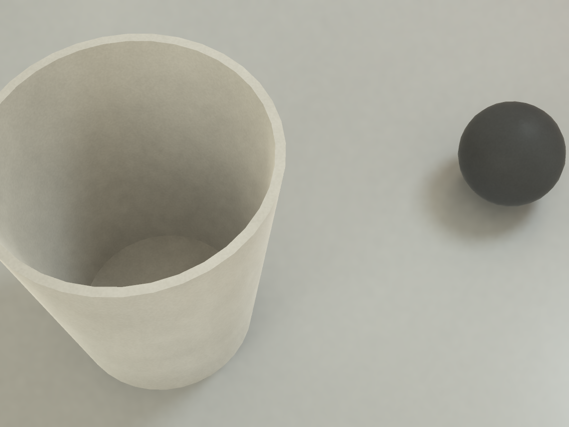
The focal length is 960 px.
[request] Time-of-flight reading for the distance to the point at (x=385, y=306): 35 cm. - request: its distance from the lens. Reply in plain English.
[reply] Using the given value, 35 cm.
